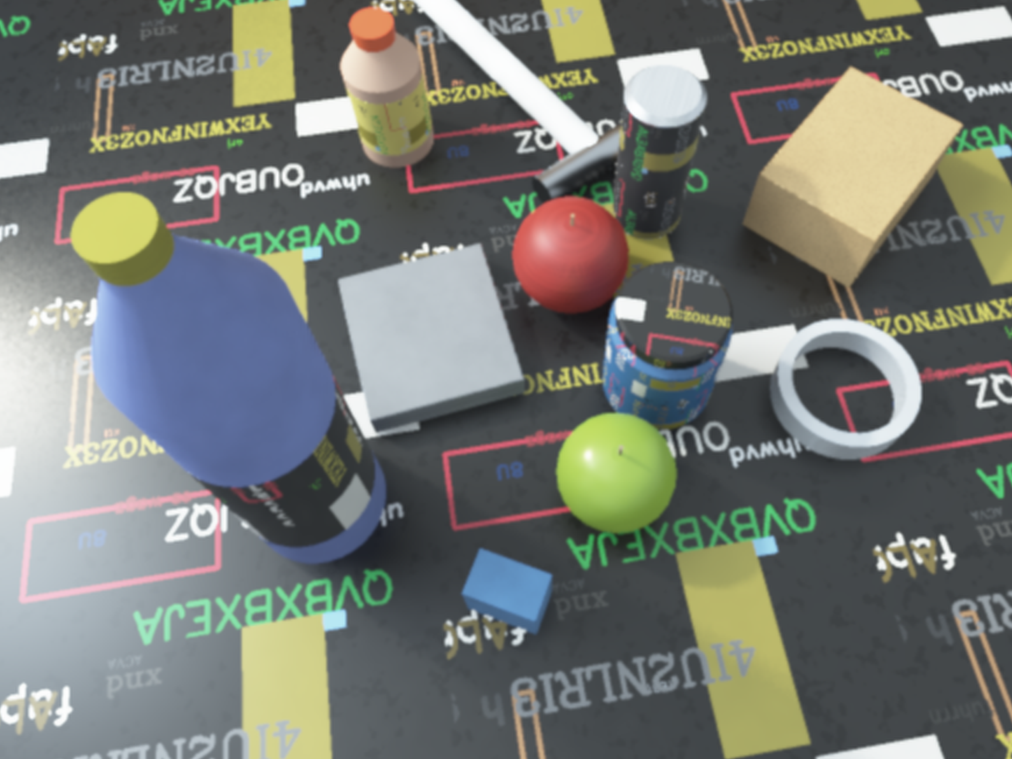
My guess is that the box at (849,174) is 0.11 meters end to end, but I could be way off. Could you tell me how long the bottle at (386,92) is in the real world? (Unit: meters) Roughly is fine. 0.12
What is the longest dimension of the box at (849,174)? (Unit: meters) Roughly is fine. 0.14
